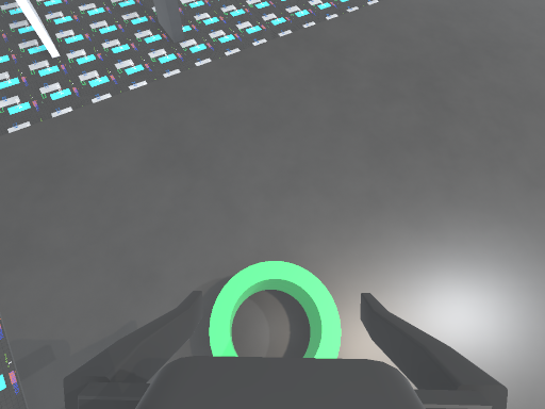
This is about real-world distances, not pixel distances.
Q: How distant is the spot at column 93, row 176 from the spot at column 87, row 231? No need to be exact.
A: Around 3 inches
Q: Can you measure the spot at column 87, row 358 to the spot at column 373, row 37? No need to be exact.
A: Around 23 inches
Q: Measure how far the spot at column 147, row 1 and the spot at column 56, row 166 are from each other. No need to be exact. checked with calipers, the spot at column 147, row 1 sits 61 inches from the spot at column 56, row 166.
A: 61 inches
